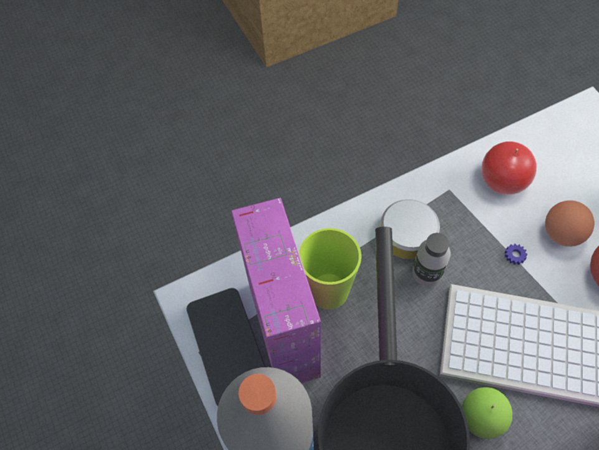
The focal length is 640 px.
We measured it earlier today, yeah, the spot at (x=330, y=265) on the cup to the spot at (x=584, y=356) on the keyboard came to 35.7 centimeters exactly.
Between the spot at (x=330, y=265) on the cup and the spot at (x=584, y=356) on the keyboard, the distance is 35.7 centimeters.
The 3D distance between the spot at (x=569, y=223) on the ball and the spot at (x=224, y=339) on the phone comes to 50.2 centimeters.
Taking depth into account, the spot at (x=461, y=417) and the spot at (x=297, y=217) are 124.2 centimeters apart.
